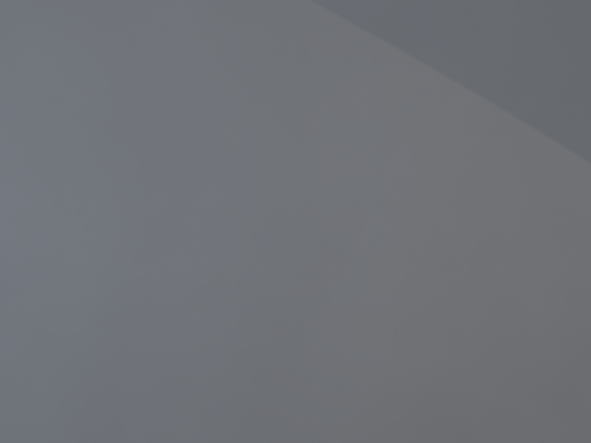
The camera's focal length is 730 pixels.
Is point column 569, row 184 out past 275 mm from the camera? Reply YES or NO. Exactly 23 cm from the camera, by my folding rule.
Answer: NO.
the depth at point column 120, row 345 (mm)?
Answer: 255 mm.
